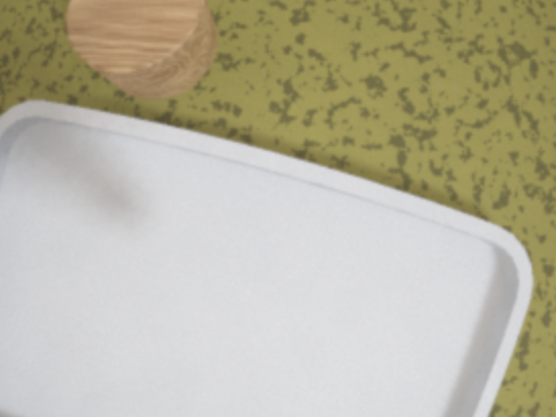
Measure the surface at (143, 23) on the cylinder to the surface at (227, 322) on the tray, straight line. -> ~123 mm
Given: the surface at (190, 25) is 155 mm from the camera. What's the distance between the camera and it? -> 155 mm
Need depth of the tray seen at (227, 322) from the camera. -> ~194 mm
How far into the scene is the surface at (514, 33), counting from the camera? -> ~200 mm
